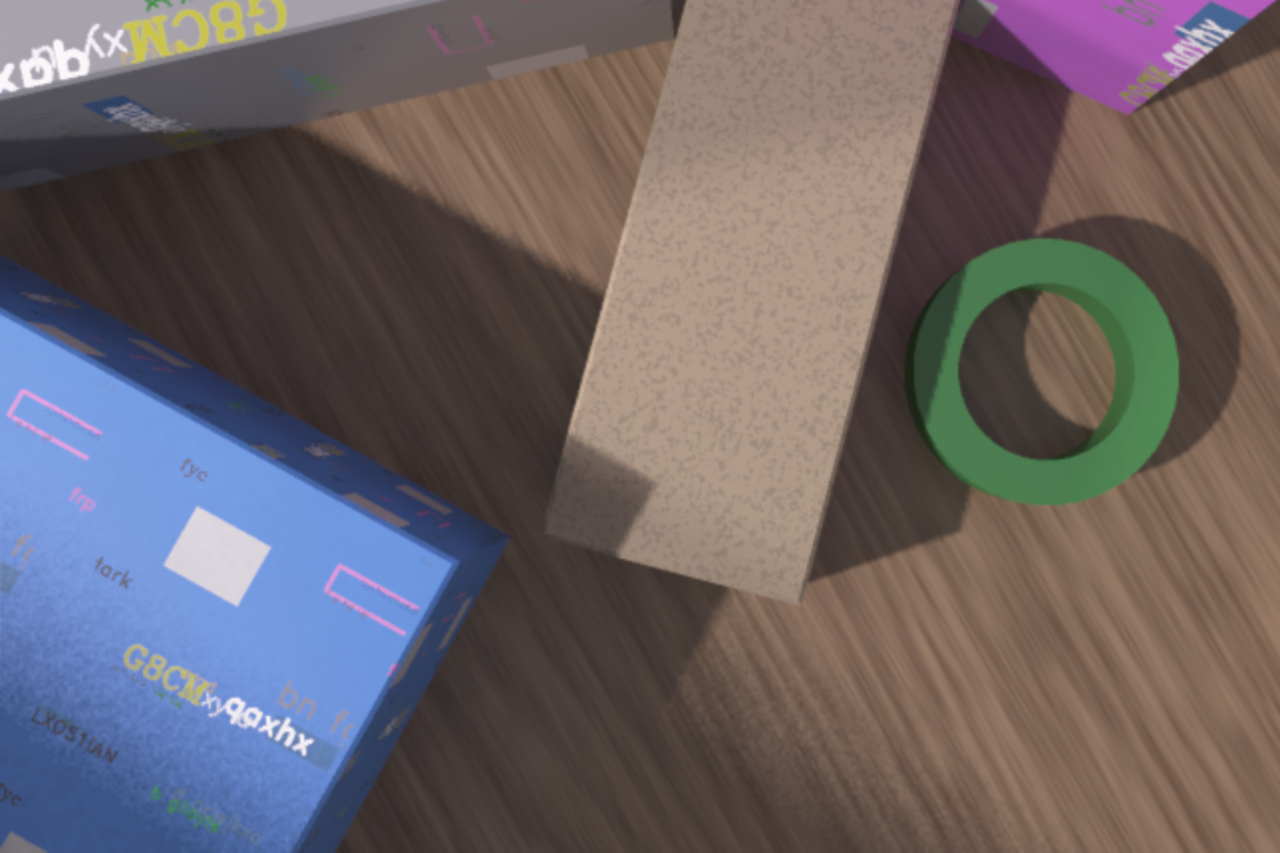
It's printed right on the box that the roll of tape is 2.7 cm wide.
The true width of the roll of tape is 2.7 cm.
